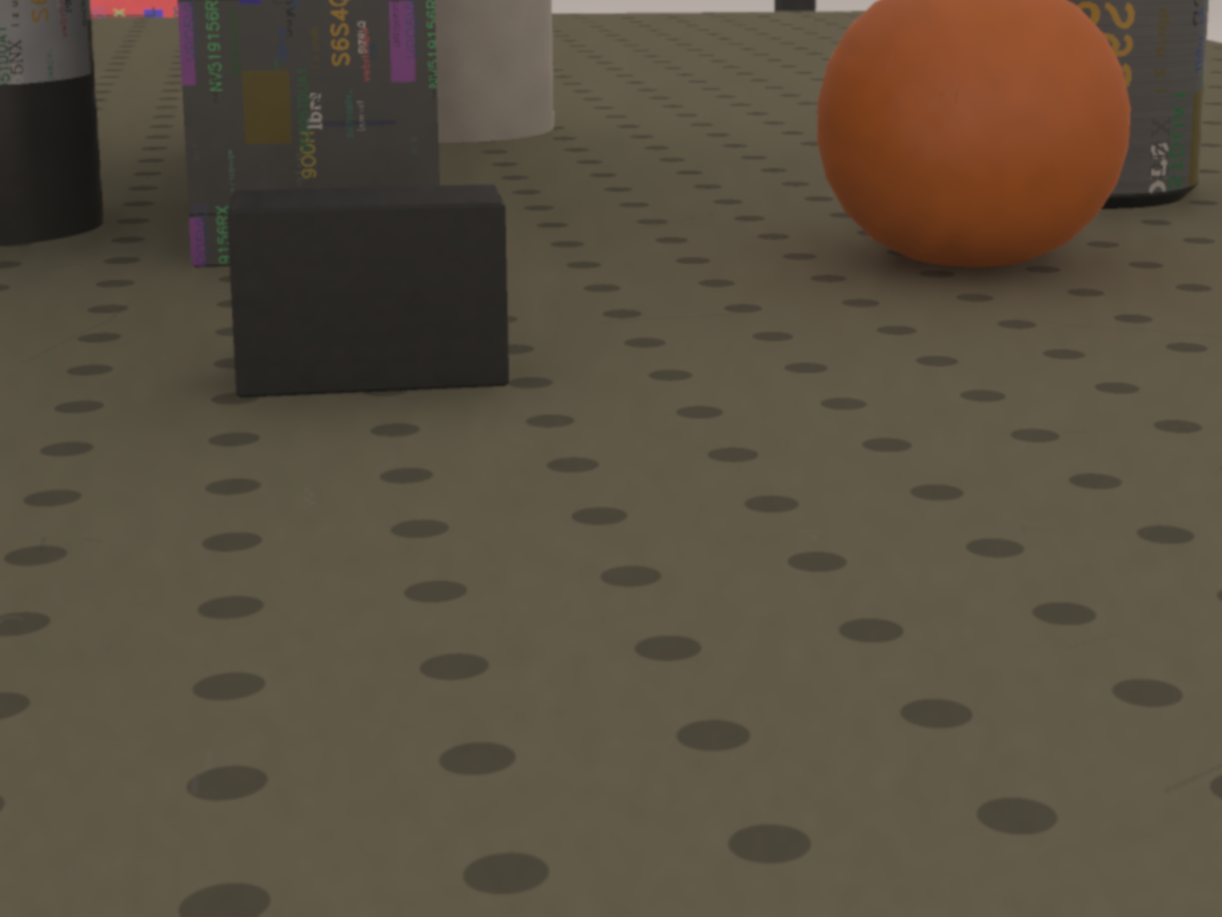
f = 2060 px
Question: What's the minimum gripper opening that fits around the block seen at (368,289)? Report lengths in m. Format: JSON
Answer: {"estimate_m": 0.049}

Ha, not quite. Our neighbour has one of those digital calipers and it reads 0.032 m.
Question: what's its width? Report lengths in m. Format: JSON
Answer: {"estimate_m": 0.032}

